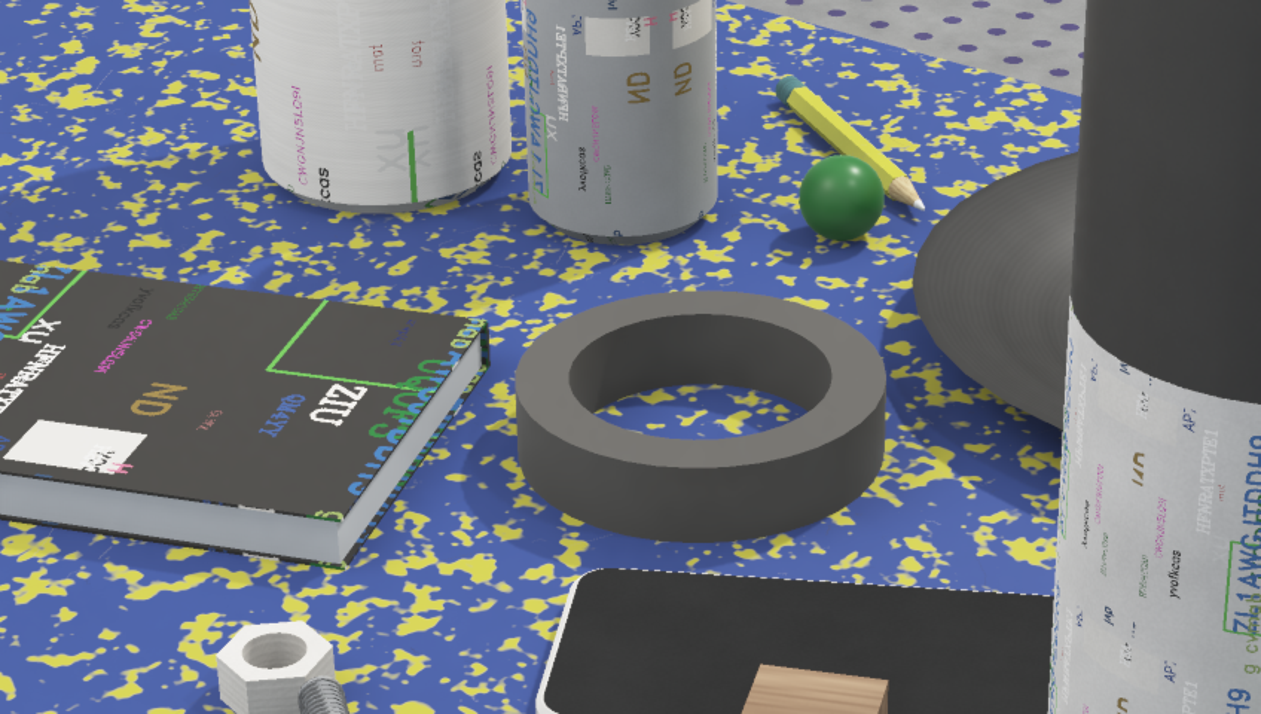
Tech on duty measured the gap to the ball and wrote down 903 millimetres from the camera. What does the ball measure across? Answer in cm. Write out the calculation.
Depth ≈ 90.3 cm (from the question)
Opposite edges: (811, 227), (870, 168)
Apparent span = √((870 - 811)² + (227 - 168)²) = 83 px
Focal length ≈ 3070 px
Physical span = depth × apparent span / focal length = 90.3 × 83 / 3070 = 2.4 cm
